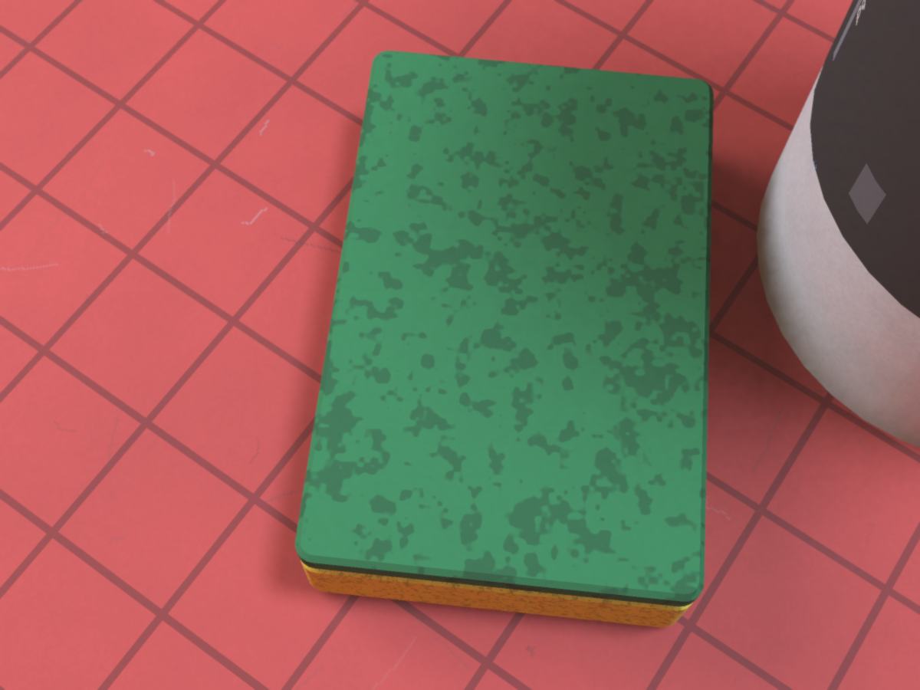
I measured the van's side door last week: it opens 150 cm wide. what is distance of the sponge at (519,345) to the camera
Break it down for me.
True span ≈ 10.5 cm
Opposite edges: (494, 609), (552, 65)
Span in the image = √((552 - 494)² + (609 - 65)²) = 547 px
Focal length ≈ 1210 px
Distance = focal length × true span / span in the image = 1210 × 10.5 / 547 = 23.2 cm
